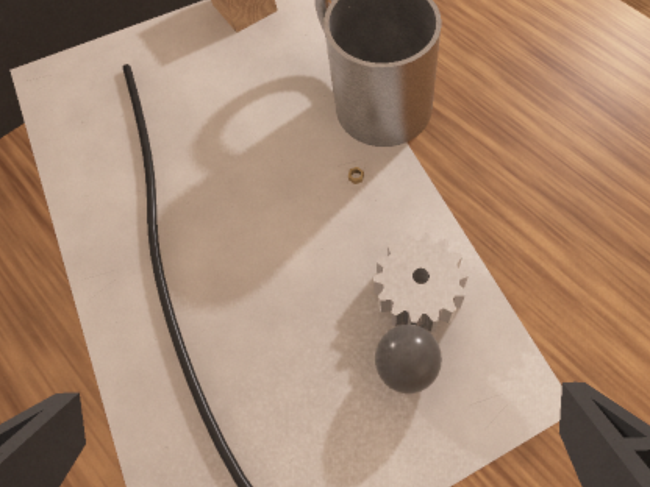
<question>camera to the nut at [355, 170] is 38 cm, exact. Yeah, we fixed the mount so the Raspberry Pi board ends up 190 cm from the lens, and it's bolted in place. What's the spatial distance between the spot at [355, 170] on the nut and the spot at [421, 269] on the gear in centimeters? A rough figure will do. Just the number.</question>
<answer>9</answer>
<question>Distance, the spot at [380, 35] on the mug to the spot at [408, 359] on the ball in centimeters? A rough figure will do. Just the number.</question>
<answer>21</answer>
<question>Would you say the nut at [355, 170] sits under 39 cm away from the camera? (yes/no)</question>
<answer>yes</answer>
